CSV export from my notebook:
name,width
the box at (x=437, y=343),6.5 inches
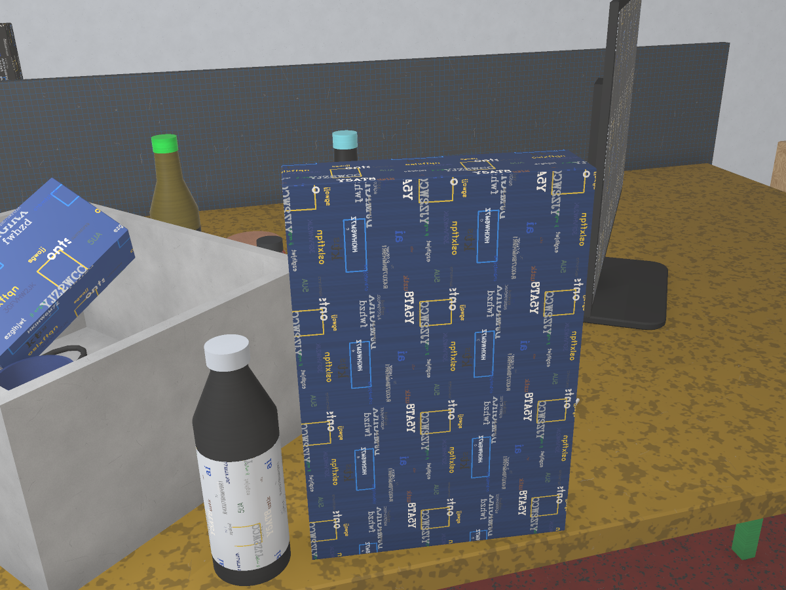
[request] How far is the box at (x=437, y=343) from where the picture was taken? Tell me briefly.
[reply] Depth: 17.1 inches.
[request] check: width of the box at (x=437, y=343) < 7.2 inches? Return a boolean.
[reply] True
